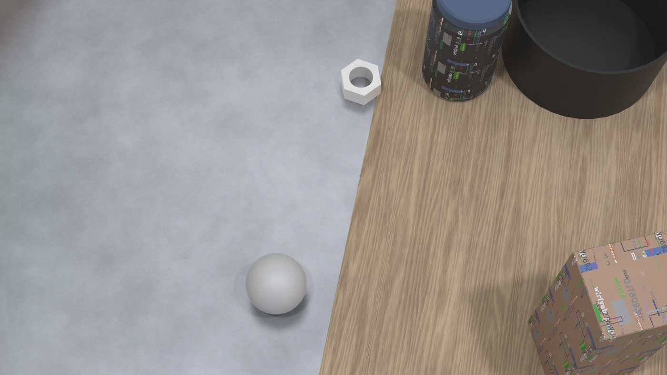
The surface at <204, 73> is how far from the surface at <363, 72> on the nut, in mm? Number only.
168

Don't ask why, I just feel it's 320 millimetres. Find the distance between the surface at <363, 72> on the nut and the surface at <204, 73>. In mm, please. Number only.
168

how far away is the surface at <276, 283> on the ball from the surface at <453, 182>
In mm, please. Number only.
219

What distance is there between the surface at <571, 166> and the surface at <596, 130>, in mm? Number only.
50

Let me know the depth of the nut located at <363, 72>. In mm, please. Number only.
1013

